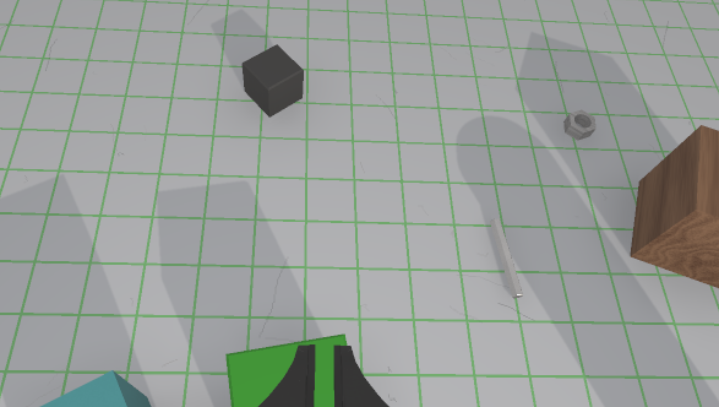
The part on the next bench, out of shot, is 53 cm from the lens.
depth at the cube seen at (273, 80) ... 31.3 cm
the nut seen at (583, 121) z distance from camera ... 35.6 cm
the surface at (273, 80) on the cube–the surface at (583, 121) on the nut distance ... 19.9 cm
